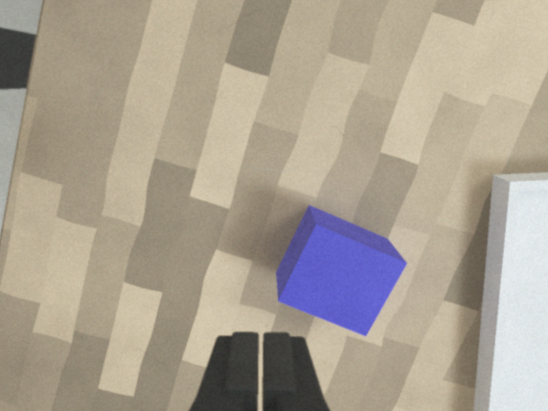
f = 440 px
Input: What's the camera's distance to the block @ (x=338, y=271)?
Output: Roughly 20 centimeters from the viewpoint.
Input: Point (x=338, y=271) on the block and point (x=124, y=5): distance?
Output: About 16 centimeters apart.
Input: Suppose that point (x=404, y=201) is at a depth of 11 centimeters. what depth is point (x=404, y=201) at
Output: 11 centimeters from the camera.
